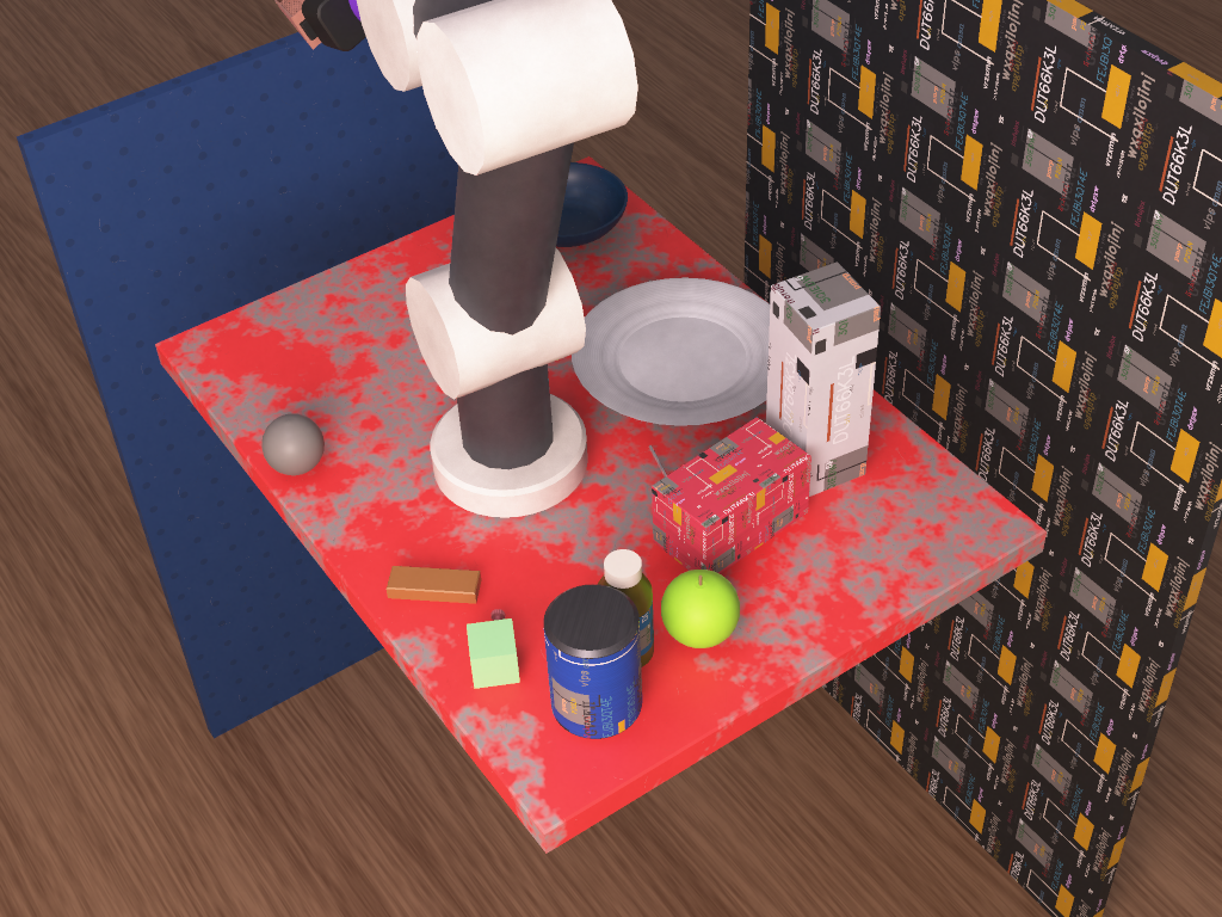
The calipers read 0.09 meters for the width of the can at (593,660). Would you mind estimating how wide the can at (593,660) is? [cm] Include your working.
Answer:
True size ≈ 9.0 cm (given)
Answer: 9.0 cm
